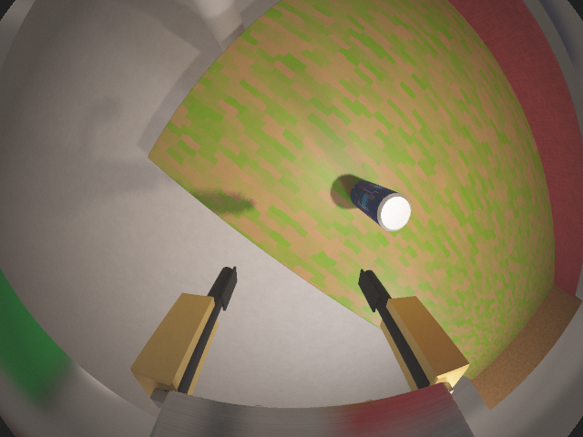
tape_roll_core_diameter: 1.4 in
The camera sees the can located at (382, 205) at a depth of 10.4 in.
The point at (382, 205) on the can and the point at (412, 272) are 11.4 in apart.
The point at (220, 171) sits 14.7 in from the camera.
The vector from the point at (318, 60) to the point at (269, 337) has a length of 62.4 in.
